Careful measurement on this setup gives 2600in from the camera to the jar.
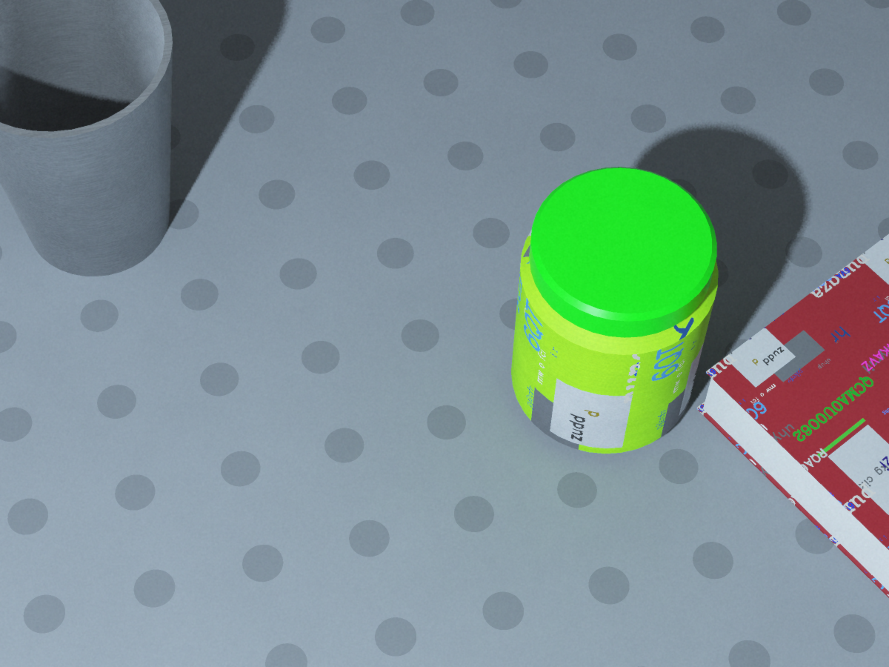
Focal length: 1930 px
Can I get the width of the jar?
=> about 2.8in
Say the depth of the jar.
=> Roughly 26.6in. The 2600in figure must have the wrong number or unit.
